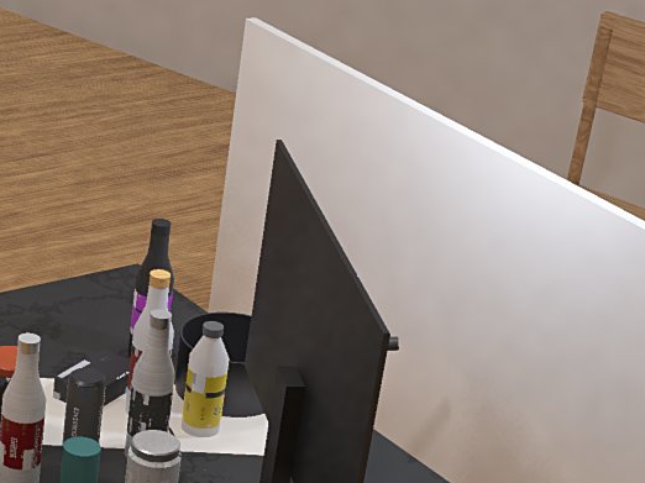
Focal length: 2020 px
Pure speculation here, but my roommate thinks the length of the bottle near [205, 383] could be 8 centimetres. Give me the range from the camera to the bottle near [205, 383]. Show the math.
Real size ≈ 18.1 cm
Edge pixels: (199, 437), (214, 321)
Size in the image = √((214 - 199)² + (437 - 321)²) = 117 px
Distance from the camera = focal length · real size / size in the image = 2020 · 18.1 / 117 = 312.5 cm
